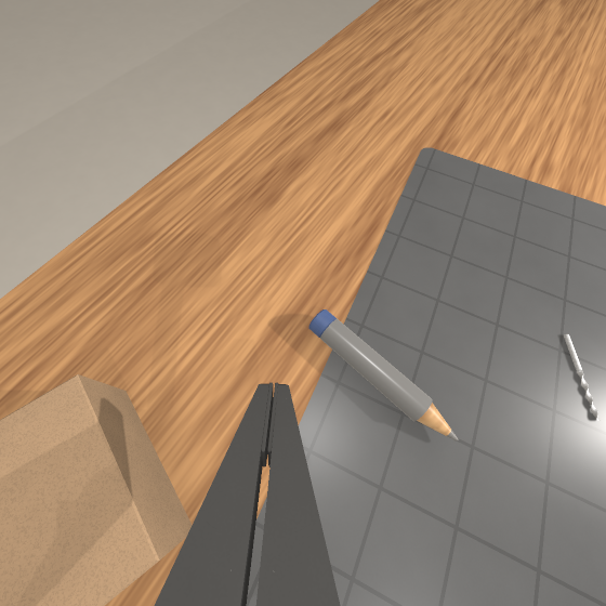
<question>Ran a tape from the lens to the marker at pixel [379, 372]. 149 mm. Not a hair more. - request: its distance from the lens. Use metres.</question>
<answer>0.149 m</answer>
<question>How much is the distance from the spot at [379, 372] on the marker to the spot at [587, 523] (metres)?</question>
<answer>0.113 m</answer>
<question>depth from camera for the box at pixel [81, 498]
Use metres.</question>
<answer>0.101 m</answer>
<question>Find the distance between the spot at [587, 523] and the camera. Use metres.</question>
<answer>0.137 m</answer>
